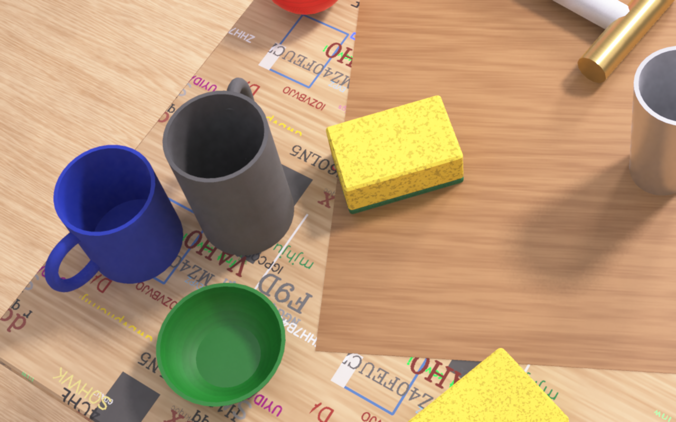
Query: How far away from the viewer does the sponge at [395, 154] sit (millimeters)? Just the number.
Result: 813
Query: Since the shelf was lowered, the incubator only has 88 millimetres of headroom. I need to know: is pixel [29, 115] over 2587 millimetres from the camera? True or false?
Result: False
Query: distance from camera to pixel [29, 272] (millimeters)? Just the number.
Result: 1710
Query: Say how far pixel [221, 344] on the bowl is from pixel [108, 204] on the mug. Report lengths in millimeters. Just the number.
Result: 154
